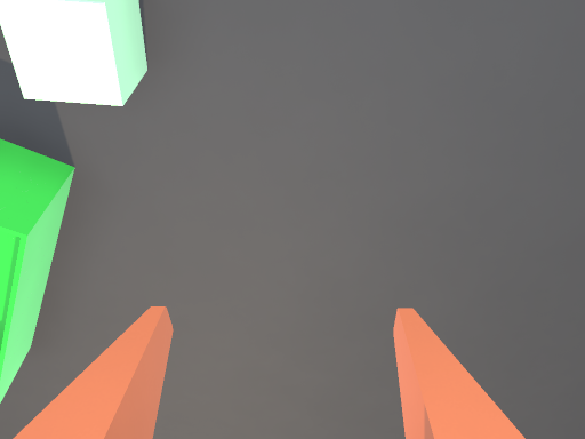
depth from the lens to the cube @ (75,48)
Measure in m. 0.223 m
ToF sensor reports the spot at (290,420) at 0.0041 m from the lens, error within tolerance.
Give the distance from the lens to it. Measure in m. It looks closer to 0.56 m, so I'd double-check that 0.0041 m.
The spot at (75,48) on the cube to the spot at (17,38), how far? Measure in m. 0.027 m
